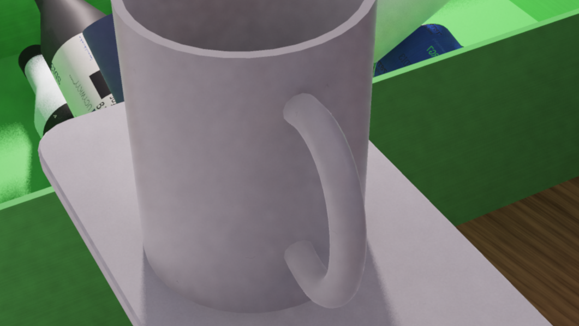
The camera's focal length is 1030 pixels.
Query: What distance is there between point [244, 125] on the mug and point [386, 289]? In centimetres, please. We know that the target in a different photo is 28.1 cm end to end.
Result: roughly 9.1 cm
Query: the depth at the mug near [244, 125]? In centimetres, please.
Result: roughly 28.4 cm
